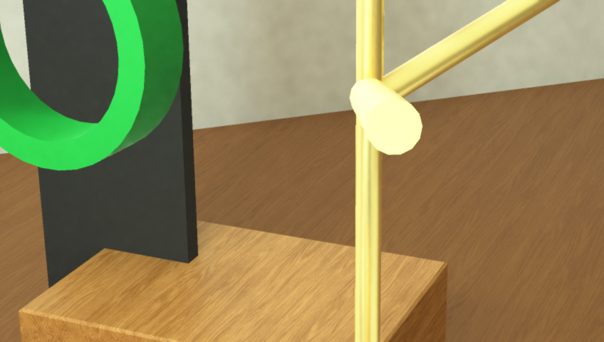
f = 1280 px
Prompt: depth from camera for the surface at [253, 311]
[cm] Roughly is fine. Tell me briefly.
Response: Close to 184 centimeters.

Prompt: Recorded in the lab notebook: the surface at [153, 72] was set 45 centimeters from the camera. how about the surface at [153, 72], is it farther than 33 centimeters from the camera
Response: yep

